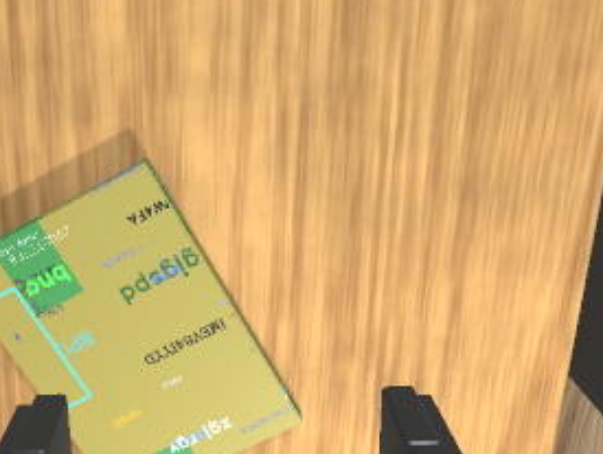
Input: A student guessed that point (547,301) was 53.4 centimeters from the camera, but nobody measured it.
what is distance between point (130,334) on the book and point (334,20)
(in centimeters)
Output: Estimated: 21.6 centimeters.
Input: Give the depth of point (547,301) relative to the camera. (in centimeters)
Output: 44.5 centimeters from the camera.
